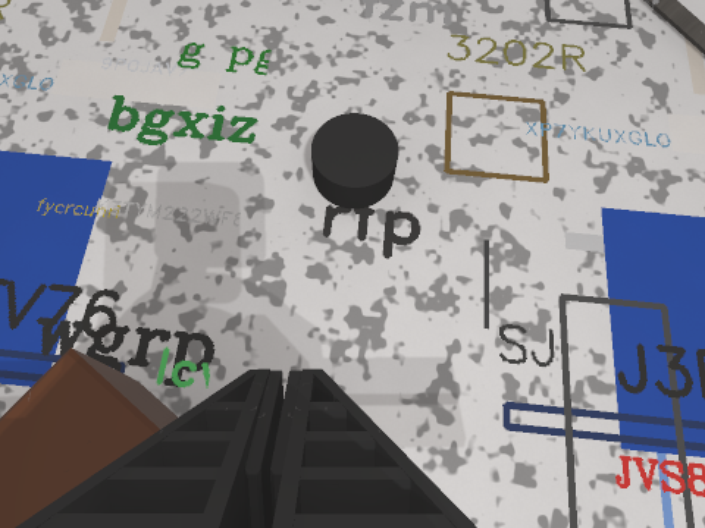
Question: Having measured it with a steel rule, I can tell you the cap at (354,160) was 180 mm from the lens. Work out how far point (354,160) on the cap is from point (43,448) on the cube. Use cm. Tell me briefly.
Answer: It comes to 11.8 cm.

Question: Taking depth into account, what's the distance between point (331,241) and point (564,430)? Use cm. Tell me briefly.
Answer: It comes to 9.4 cm.

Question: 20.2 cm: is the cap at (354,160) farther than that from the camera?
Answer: no

